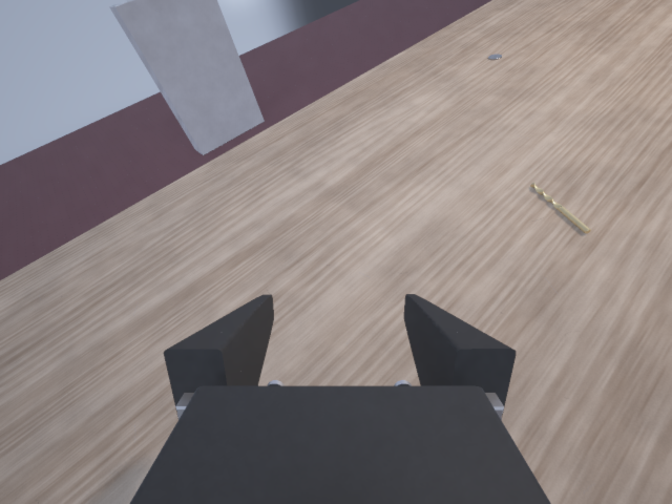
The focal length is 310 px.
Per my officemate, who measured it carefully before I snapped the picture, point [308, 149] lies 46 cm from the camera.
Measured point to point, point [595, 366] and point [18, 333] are 52.6 cm apart.
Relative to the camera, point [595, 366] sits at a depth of 19.7 cm.
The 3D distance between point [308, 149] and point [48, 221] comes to 278.6 cm.
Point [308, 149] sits 46 cm from the camera.
